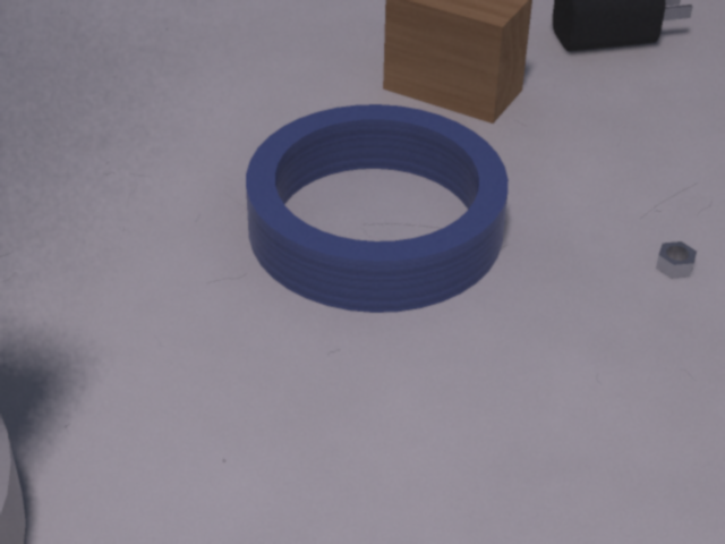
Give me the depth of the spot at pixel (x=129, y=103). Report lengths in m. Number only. 0.559
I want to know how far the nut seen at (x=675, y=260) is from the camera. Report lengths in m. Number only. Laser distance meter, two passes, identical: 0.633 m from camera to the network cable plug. 0.473
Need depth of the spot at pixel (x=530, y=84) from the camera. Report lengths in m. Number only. 0.575
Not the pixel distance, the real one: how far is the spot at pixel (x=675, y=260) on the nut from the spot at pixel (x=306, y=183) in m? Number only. 0.147
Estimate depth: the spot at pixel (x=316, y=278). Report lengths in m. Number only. 0.455
